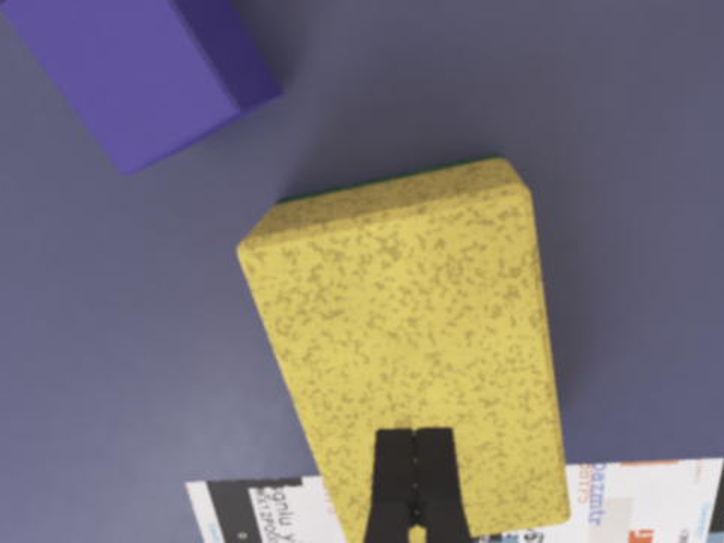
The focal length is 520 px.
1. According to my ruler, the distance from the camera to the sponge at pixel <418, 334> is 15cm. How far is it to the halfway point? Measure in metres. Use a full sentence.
That comes to 0.075 m.
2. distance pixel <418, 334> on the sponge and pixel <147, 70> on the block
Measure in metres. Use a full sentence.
Between pixel <418, 334> on the sponge and pixel <147, 70> on the block, the distance is 0.096 m.
